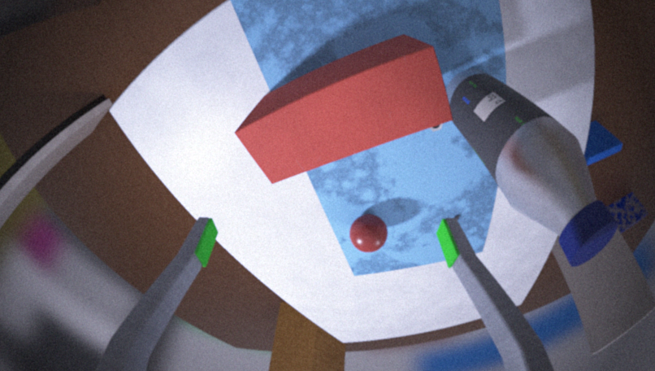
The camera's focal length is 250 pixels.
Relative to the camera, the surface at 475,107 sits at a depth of 5 inches.
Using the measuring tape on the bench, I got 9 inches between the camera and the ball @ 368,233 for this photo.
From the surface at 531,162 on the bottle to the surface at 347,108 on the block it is 4 inches.
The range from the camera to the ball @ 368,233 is 9 inches.
